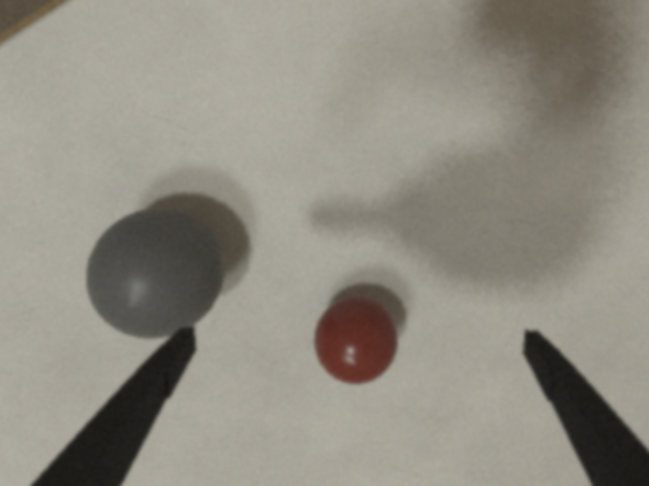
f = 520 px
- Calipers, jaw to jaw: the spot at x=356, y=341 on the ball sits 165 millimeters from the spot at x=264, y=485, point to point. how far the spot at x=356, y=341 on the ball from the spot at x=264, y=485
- 165 millimeters.
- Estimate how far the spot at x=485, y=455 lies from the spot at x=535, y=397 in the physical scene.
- About 57 millimeters.
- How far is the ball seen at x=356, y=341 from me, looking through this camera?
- About 291 millimeters.
